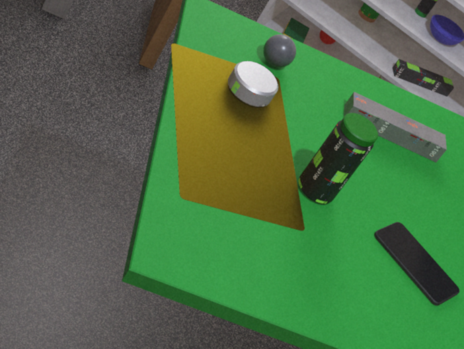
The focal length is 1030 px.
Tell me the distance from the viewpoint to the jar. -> Approx. 162 cm
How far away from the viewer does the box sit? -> Approx. 189 cm
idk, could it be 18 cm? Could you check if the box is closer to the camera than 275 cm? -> Yes
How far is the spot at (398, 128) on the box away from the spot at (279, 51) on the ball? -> Approx. 26 cm
